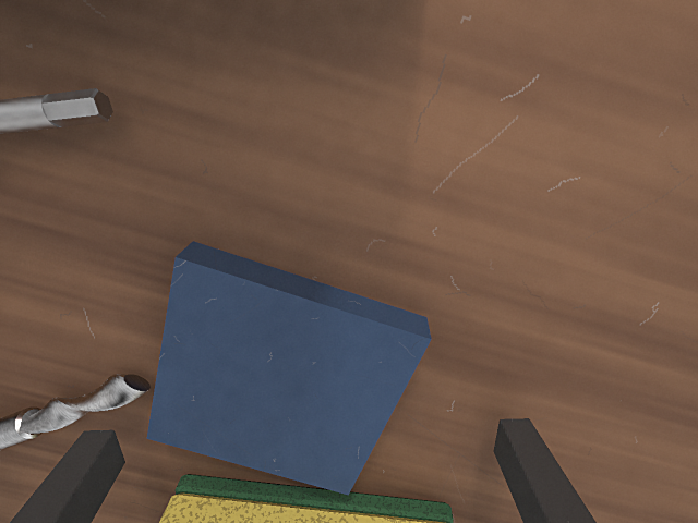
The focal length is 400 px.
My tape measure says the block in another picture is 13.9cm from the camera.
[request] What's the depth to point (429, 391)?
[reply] 11.1cm
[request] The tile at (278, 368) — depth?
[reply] 9.9cm
